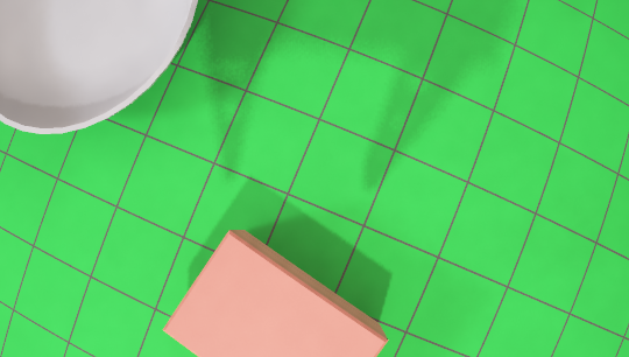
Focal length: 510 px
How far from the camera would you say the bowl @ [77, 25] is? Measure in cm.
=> 27.4
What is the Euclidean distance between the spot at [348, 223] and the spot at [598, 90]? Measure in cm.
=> 16.8
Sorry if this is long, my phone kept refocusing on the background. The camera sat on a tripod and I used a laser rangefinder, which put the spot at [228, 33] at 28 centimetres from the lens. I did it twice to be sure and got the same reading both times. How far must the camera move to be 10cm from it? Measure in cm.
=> 18
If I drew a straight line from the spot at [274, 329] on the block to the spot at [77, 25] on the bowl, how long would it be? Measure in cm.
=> 21.6
